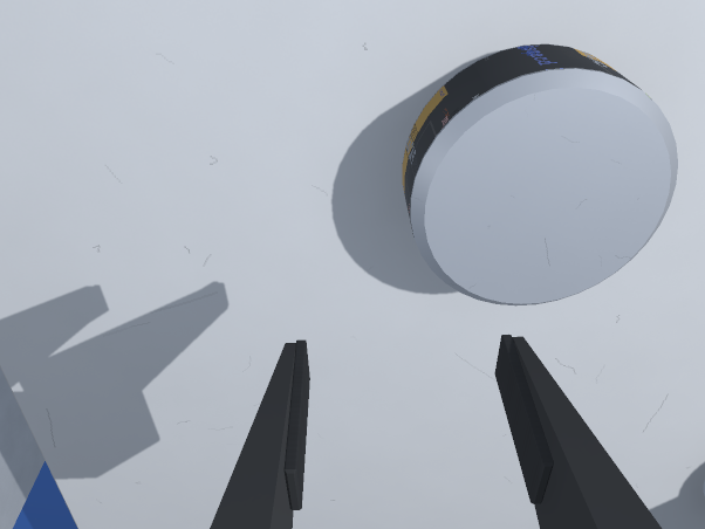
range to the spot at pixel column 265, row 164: 8 in
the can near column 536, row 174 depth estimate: 7 in
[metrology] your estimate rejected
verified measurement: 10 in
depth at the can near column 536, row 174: 10 in
